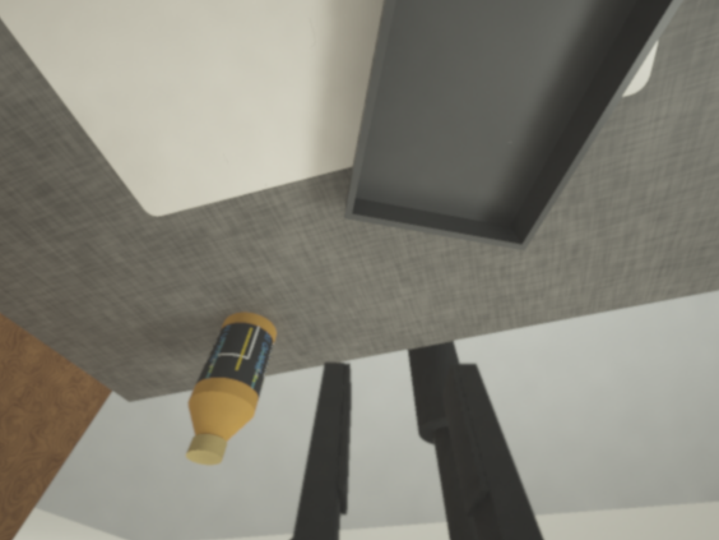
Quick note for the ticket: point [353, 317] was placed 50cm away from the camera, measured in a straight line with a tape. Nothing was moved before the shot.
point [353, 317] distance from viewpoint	50cm.
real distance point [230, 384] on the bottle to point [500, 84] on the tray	44cm.
